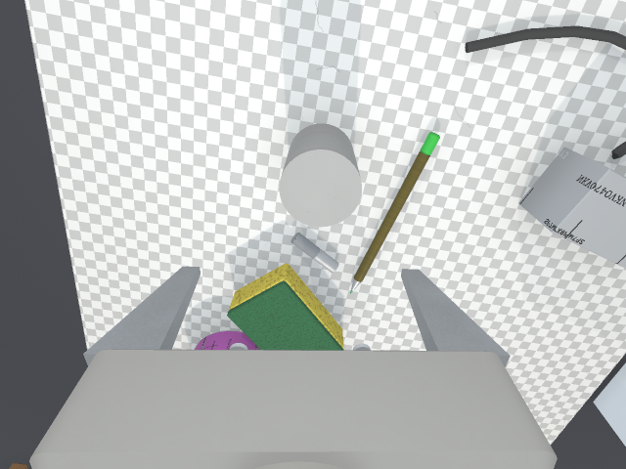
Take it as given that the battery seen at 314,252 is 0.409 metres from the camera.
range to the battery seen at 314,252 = 0.409 metres.
